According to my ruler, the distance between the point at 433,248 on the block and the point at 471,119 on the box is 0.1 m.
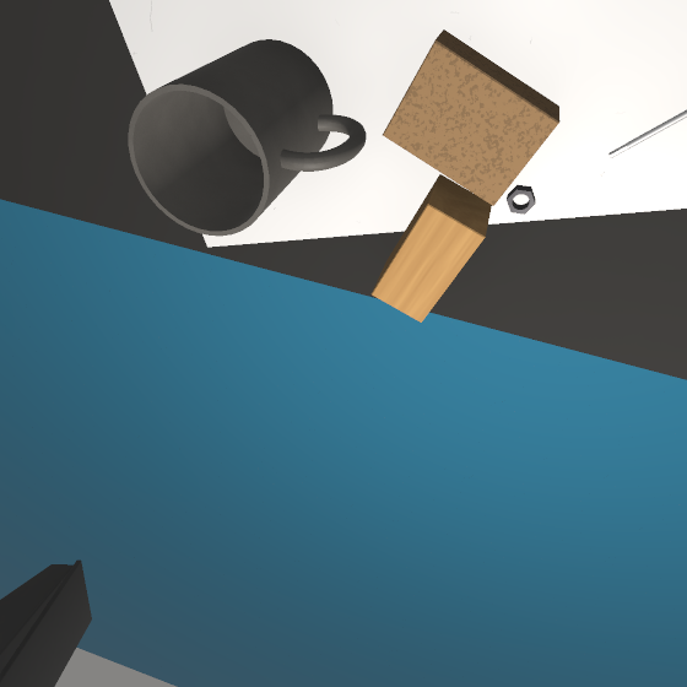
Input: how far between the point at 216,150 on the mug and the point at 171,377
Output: approximately 2.043 m
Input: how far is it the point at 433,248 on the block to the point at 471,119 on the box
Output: 0.1 m
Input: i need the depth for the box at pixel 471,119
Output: approximately 0.407 m
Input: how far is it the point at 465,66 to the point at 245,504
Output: approximately 2.728 m
